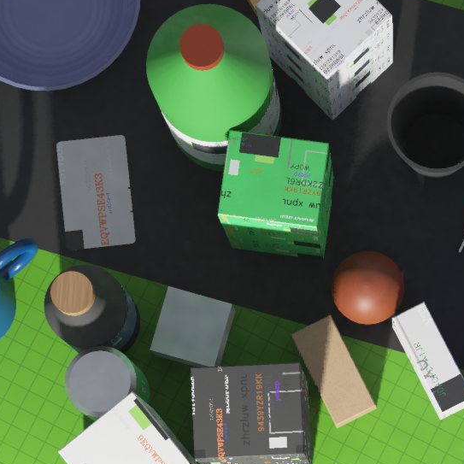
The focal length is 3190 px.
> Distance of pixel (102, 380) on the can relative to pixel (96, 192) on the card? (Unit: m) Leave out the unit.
0.21
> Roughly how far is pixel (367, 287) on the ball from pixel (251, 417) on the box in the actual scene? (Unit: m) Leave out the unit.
0.2
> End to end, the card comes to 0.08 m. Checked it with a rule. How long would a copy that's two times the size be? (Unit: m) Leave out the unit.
0.16
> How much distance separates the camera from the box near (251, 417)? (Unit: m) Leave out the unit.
2.15
